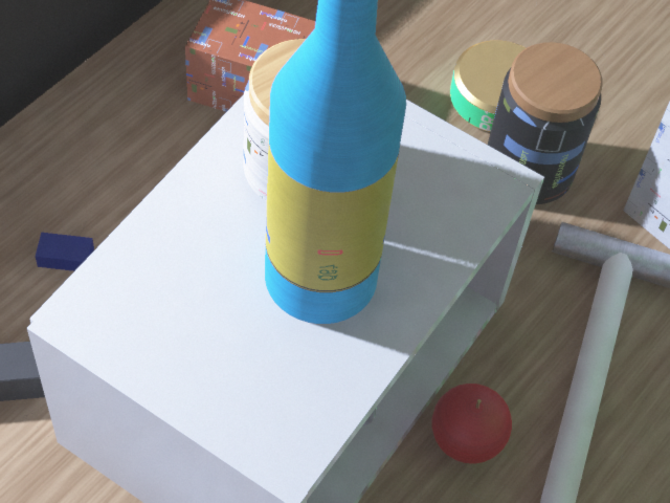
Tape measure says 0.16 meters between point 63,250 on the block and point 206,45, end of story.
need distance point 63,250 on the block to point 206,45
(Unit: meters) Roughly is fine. 0.16
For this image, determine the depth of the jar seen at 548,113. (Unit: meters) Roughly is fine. 0.8
